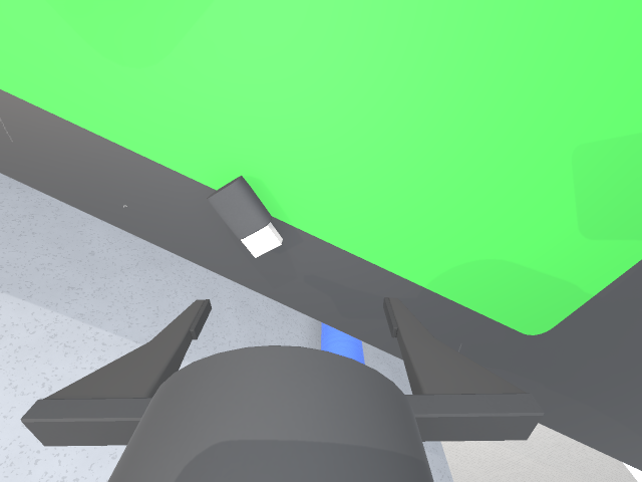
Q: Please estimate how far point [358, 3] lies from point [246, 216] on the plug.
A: Approximately 9.4 cm.
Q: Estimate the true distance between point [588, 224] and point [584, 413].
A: Roughly 18.1 cm.
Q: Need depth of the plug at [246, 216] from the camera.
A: I'd say 13.1 cm.
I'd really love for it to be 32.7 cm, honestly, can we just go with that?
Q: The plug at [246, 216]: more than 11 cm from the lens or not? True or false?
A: true
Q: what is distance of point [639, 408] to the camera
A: Roughly 21.8 cm.
